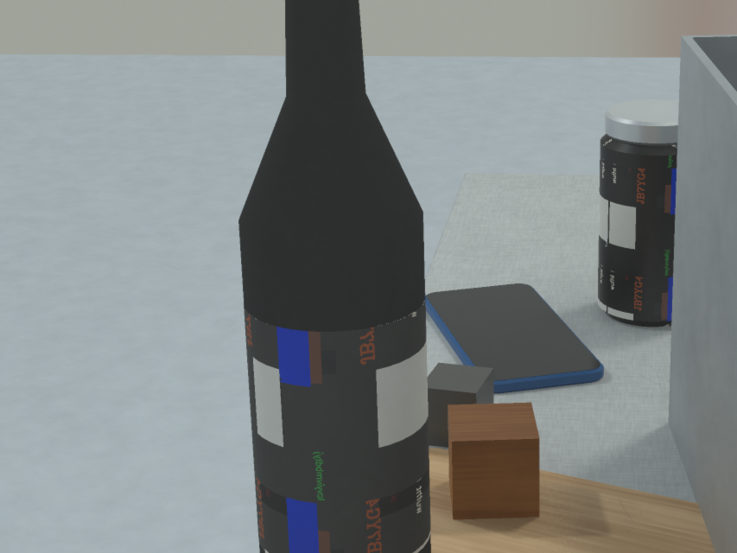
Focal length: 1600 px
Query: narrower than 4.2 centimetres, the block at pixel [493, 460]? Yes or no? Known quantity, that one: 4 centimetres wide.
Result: Yes.
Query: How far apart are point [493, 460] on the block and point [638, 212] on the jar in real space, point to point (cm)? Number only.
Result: 24.9
